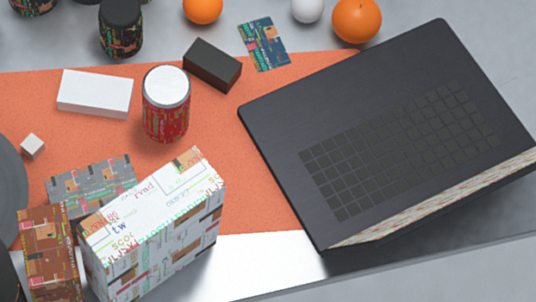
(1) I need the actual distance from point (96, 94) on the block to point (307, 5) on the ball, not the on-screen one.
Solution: roughly 0.34 metres
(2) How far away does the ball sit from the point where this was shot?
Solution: roughly 1.49 metres
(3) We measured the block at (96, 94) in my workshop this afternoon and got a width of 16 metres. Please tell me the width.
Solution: About 0.06 metres, going by the photo. Is 16 metres a typo?
